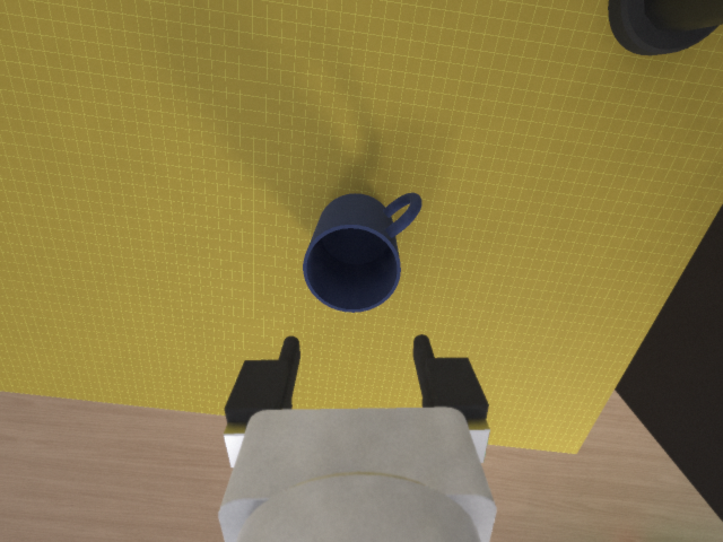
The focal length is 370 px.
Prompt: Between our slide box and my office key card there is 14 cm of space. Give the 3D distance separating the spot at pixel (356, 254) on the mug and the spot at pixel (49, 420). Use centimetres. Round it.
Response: I get 187 cm.

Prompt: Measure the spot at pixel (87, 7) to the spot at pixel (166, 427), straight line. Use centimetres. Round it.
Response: Just about 165 cm.

